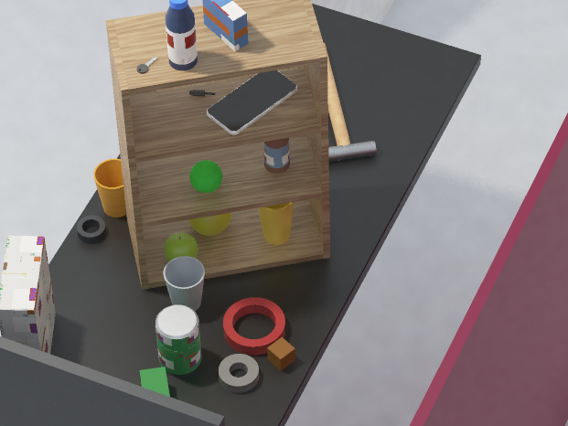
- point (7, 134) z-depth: 20 ft
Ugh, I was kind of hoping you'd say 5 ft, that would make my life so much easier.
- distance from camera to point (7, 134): 20 ft
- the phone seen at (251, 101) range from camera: 14 ft
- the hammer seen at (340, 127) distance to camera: 16 ft
